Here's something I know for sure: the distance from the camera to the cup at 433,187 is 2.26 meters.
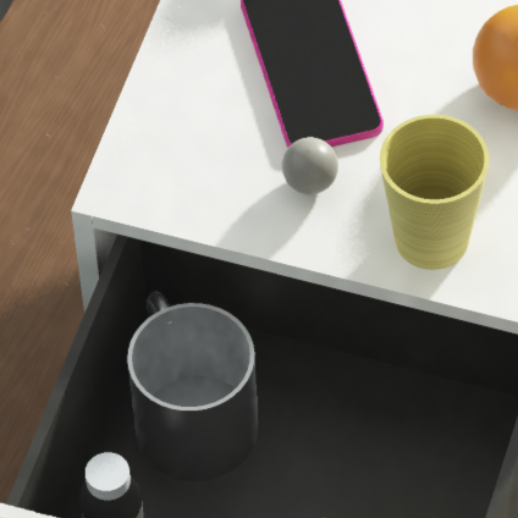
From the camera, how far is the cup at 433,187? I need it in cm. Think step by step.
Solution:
Distance ≈ 226.0 cm, as given
No estimate is needed, so the answer is 226.0 cm.
